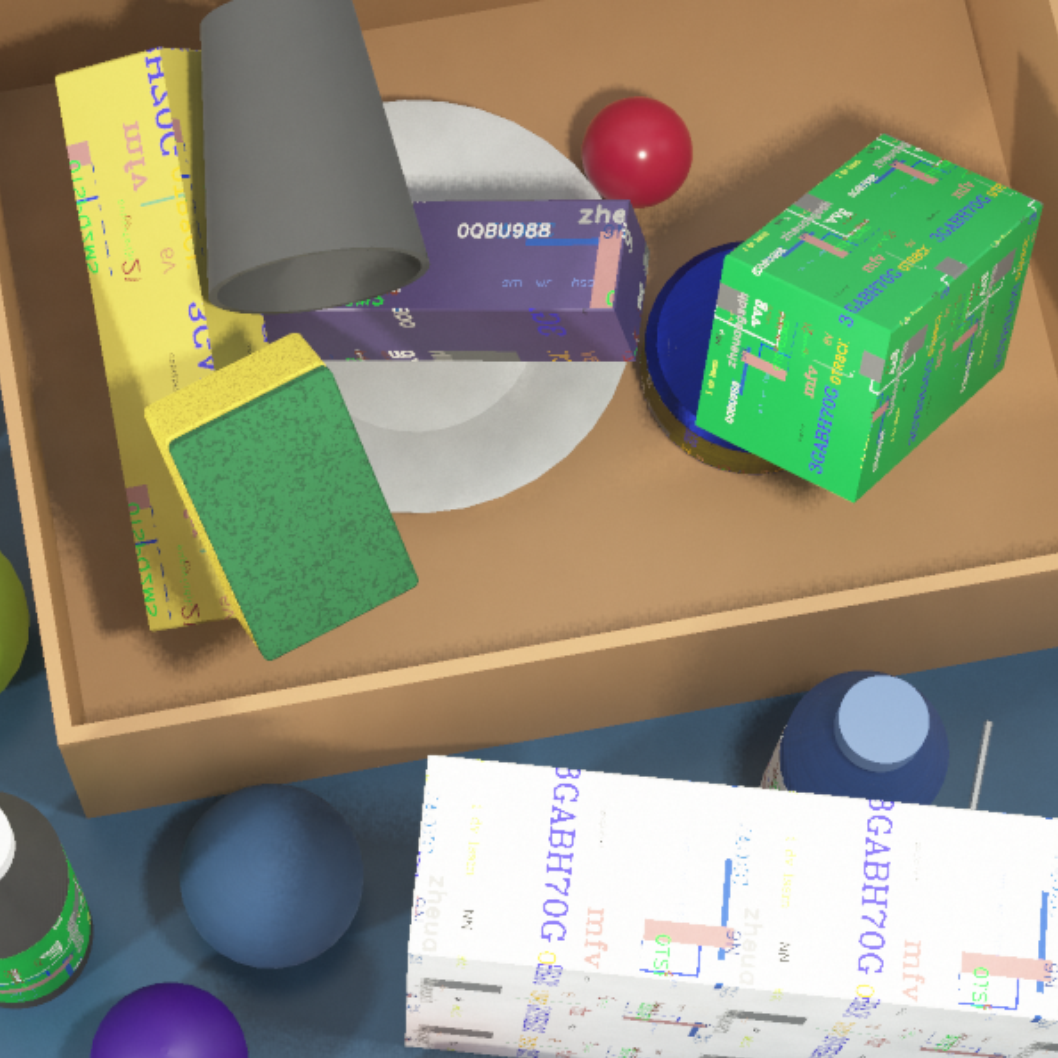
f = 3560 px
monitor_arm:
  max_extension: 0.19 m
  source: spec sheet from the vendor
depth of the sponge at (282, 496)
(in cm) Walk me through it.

Physical span ≈ 9.9 cm
Opposite edges: (226, 367), (342, 623)
Span in the image = sqrt((342 - 226)^2 + (623 - 367)^2) = 281 px
Distance from the camera = focal length * physical span / span in the image = 3560 * 9.9 / 281 = 125.4 cm
